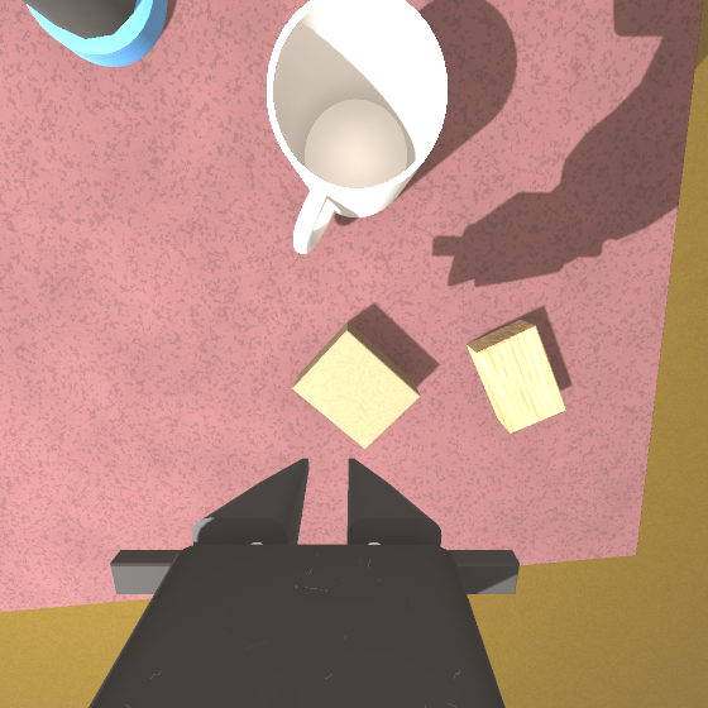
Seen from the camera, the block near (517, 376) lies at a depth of 29.2 cm.
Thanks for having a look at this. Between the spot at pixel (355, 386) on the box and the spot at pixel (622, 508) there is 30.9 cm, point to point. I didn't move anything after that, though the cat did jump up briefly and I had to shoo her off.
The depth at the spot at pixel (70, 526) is 36.8 cm.
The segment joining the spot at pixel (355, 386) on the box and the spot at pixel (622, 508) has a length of 30.9 cm.
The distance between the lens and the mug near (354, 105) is 26.3 cm.
